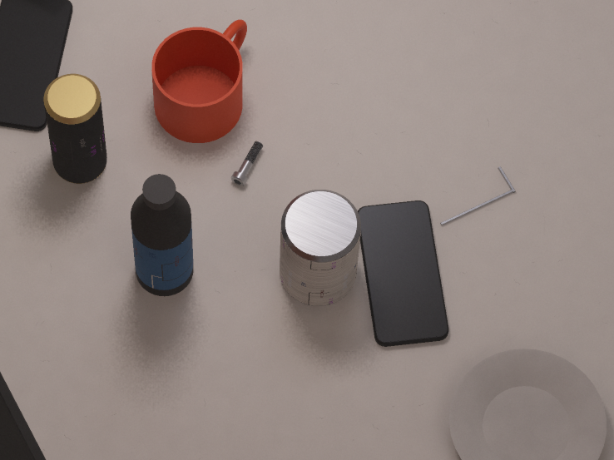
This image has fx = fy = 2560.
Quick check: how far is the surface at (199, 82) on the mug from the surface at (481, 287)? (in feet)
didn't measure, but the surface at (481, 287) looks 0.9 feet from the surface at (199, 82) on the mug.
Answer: 1.1 feet
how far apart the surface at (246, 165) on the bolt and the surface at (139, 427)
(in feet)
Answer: 0.9 feet
